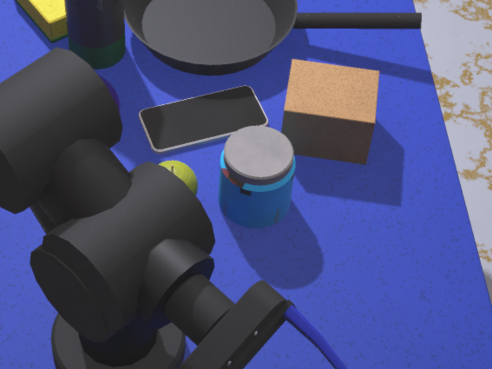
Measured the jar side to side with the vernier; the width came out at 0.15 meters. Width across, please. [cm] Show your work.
Real size = 15.0 cm (given)
So the width is 15.0 cm.
